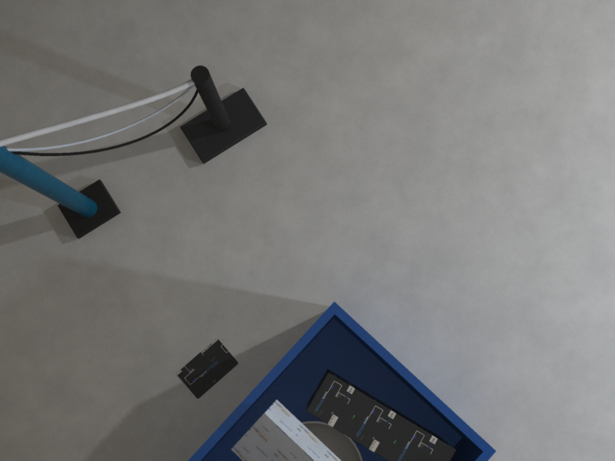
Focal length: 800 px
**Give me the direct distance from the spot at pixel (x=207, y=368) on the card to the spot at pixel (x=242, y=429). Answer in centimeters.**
11.1

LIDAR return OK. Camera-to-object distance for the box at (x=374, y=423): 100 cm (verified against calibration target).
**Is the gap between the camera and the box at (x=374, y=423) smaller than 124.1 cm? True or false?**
true

